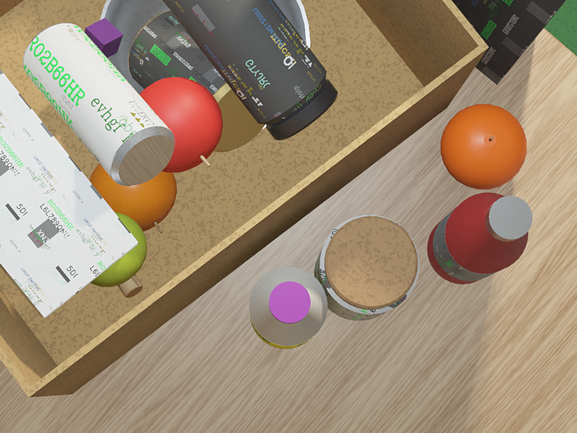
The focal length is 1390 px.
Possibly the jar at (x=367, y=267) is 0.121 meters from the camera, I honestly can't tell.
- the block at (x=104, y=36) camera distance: 1.115 meters
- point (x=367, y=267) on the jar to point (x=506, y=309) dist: 0.195 meters
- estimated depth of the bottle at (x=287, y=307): 1 meter
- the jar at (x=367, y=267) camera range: 1.036 meters
